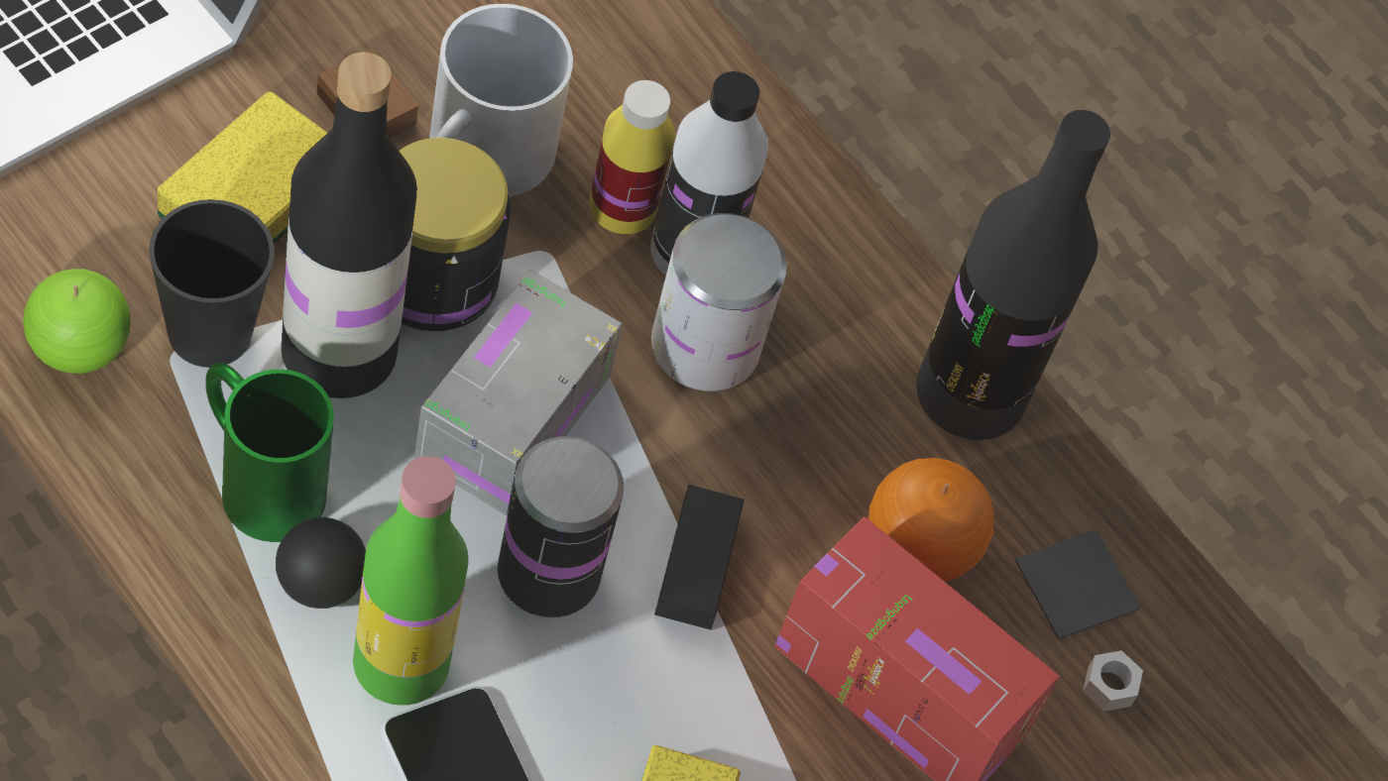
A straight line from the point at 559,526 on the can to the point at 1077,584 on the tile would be 0.37 m long.
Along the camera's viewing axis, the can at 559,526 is 1.82 m out.
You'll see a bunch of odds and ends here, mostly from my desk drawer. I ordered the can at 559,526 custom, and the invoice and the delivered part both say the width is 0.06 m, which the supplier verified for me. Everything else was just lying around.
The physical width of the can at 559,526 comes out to 0.06 m.
